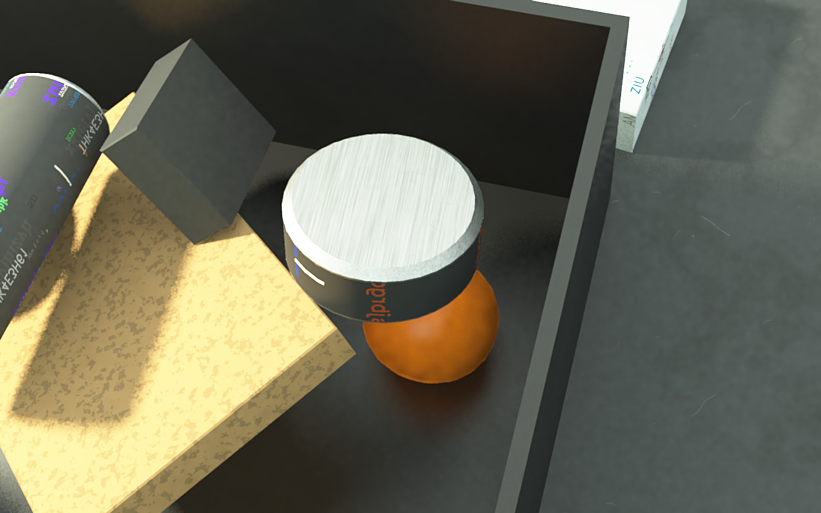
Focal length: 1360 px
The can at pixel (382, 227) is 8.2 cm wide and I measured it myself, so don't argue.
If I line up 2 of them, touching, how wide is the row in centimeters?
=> 16.4 cm.
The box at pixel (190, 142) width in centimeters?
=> 6.8 cm.
